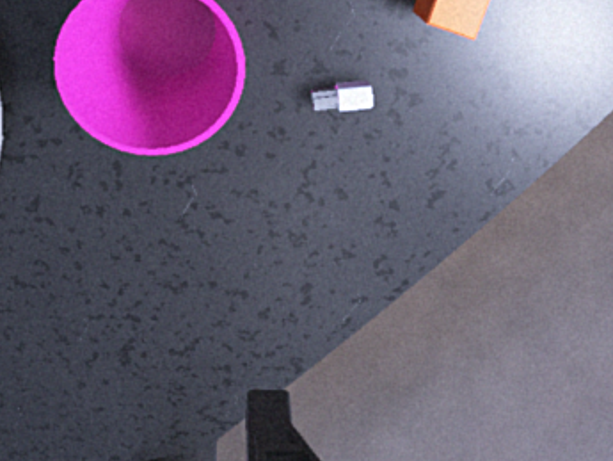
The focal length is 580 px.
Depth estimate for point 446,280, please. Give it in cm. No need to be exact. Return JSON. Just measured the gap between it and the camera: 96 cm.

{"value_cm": 96}

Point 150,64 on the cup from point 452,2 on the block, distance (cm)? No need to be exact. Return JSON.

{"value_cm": 21}

